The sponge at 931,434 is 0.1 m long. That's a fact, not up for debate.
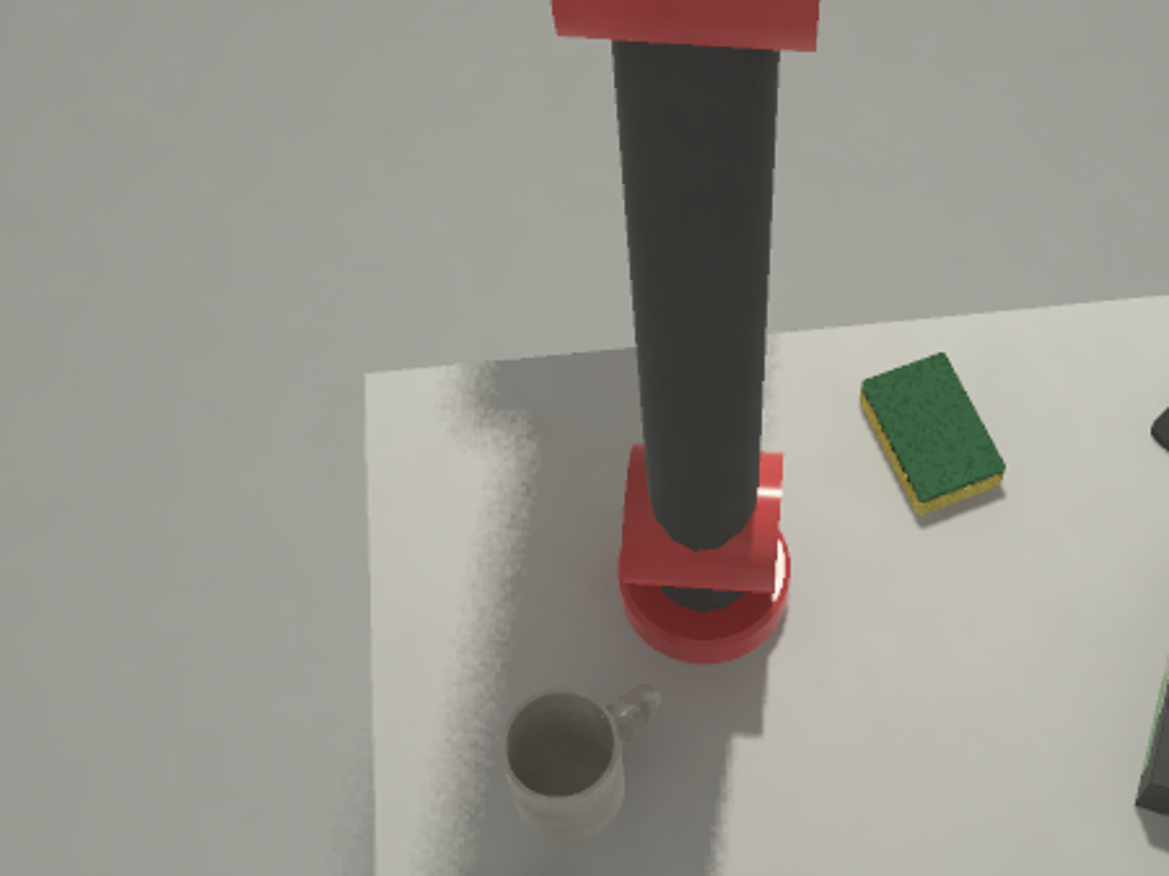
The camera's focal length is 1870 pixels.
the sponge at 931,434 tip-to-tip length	0.1 m
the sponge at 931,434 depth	1.23 m
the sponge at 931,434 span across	0.07 m
